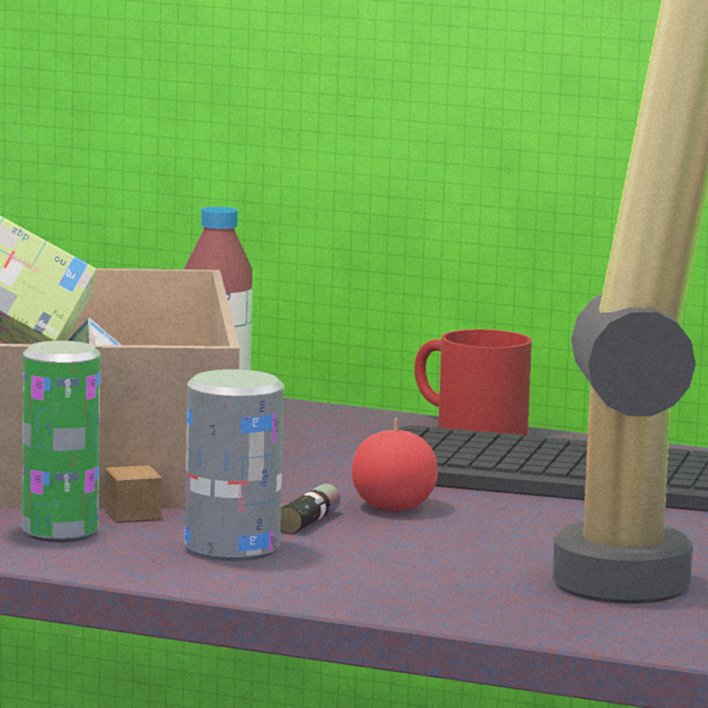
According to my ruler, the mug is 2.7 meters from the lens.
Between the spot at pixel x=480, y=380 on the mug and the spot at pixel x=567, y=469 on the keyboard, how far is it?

around 0.17 meters

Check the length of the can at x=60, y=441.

around 0.15 meters

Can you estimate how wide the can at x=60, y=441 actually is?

around 0.05 meters

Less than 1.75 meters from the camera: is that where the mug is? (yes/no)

no

